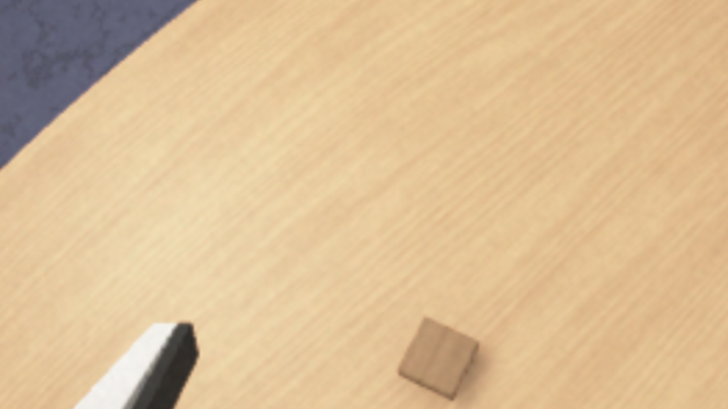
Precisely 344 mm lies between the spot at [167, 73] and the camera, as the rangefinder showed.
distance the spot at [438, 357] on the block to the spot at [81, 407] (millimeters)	210
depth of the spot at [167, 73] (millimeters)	344
